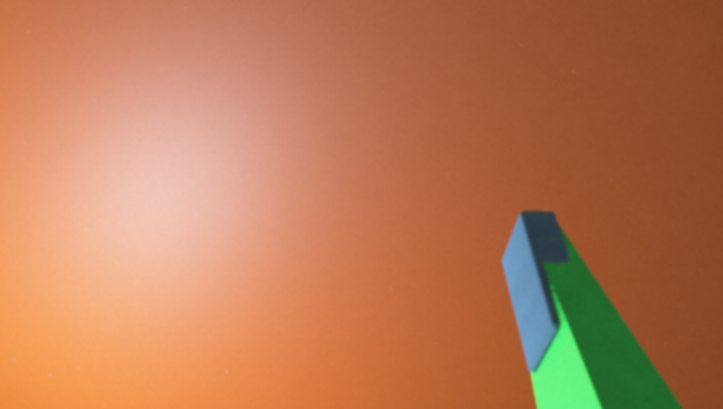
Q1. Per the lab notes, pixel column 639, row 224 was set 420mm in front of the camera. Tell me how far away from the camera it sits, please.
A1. 420mm

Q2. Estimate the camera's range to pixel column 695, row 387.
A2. 482mm

